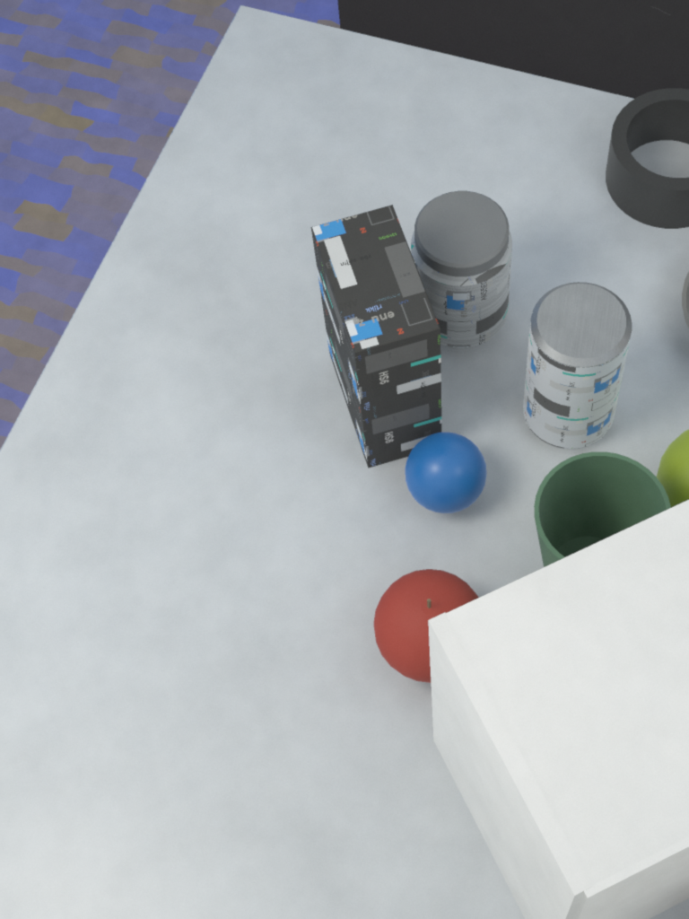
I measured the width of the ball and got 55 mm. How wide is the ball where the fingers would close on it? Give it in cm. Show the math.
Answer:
Real size = 5.5 cm, as given
No estimate is needed, so the answer is 5.5 cm.
